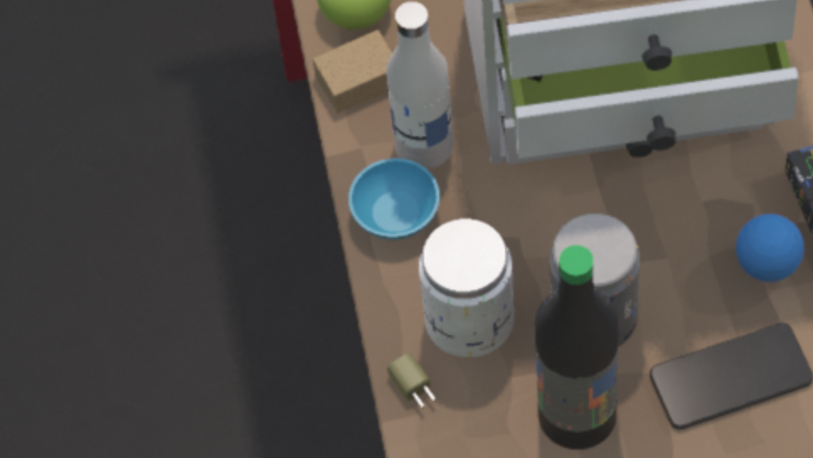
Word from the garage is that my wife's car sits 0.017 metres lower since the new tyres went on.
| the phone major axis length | 0.15 metres |
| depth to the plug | 2.56 metres |
